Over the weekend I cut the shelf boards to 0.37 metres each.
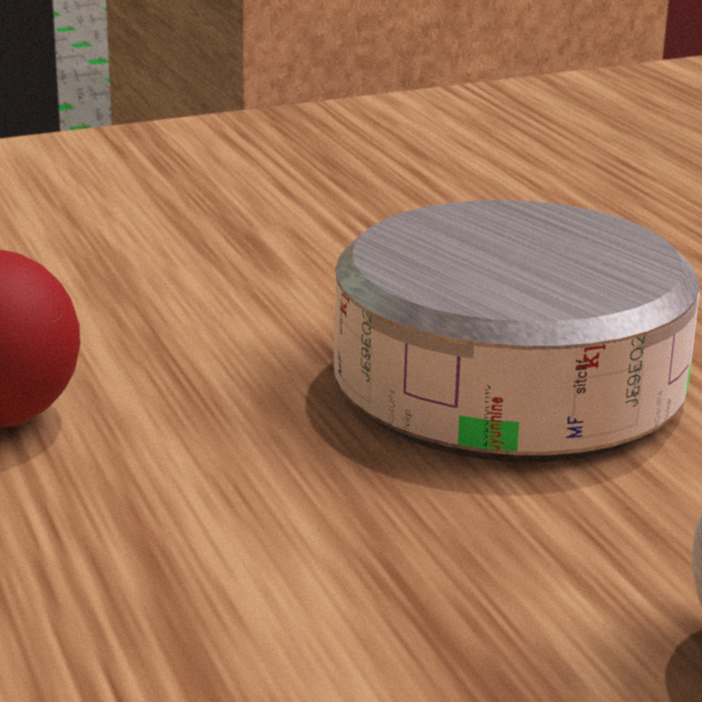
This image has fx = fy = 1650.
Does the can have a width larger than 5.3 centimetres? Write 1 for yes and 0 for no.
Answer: 1
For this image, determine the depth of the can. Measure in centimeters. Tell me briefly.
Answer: The camera is separated from the can by 35.9 centimetres.
